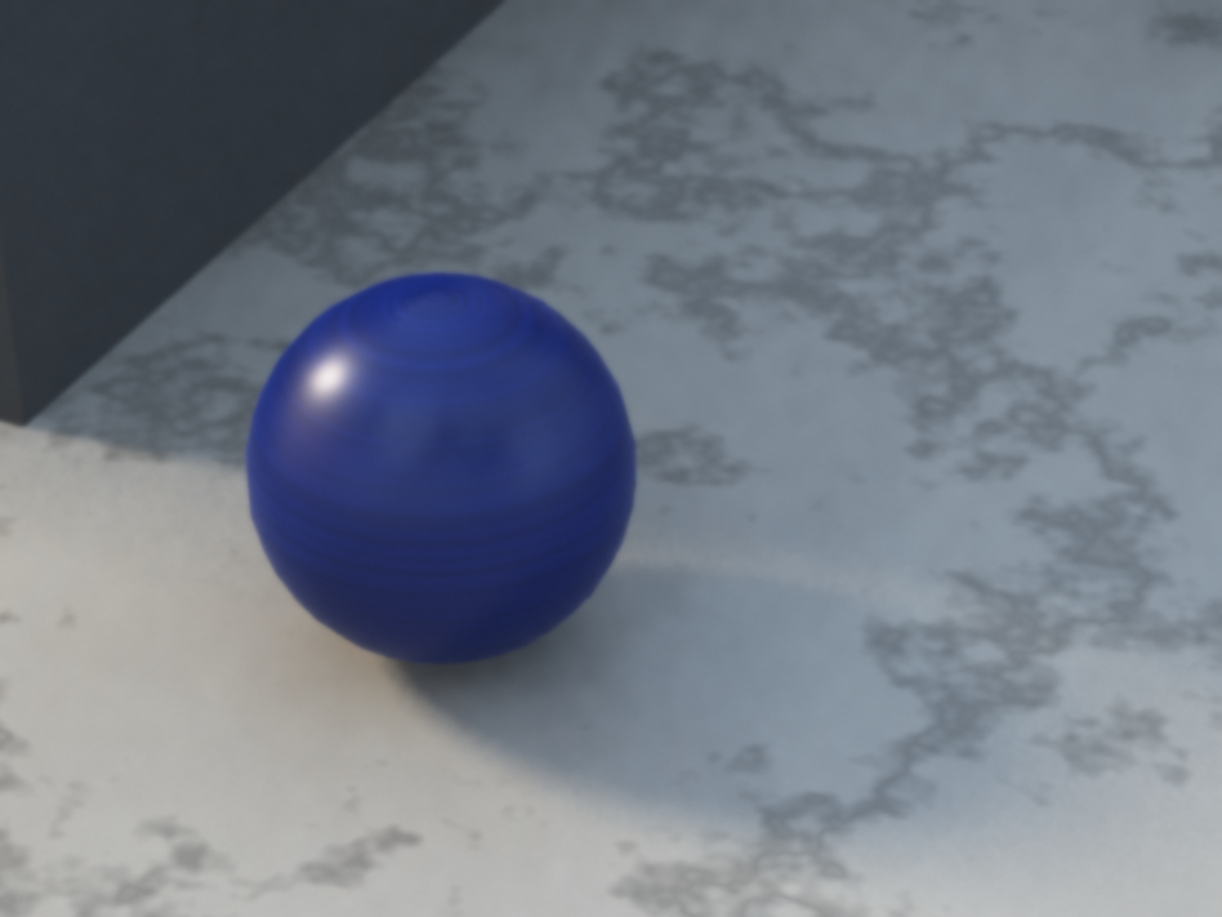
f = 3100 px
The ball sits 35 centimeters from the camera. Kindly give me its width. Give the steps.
Depth ≈ 35.0 cm (from the question)
Edge pixels: (303, 606), (580, 330)
Span in pixels = sqrt((580 - 303)^2 + (606 - 330)^2) = 391 px
Real span = depth * span in pixels / focal length = 35.0 * 391 / 3100 = 4.4 cm
